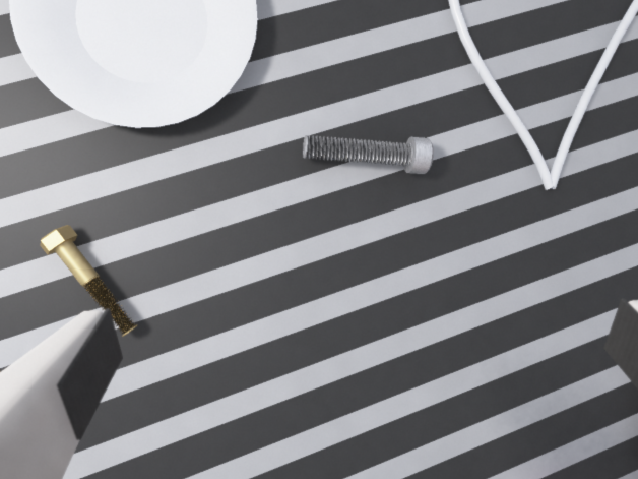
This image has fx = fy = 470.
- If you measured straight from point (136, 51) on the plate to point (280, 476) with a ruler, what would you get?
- 30.3 cm
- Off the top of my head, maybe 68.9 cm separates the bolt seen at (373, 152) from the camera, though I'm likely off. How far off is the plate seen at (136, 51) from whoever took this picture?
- 30.5 cm
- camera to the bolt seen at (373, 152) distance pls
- 31.4 cm
